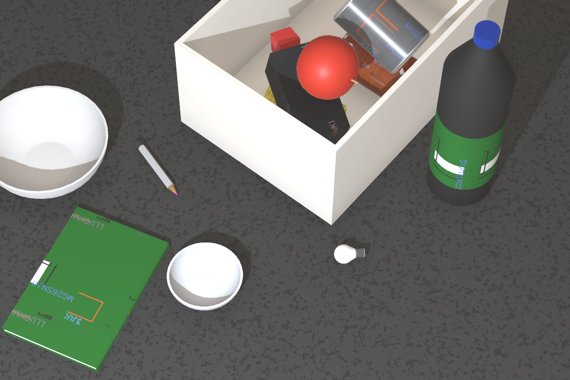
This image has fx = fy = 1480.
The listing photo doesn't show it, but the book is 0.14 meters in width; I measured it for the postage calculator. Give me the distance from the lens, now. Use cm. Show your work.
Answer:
True span ≈ 14.0 cm (your figure)
Edges: (42, 262), (131, 313)
Span in pixels = √((131 − 42)² + (313 − 262)²) = 103 px
Depth = focal length × true span / span in pixels = 1480 × 14.0 / 103 = 201.2 cm
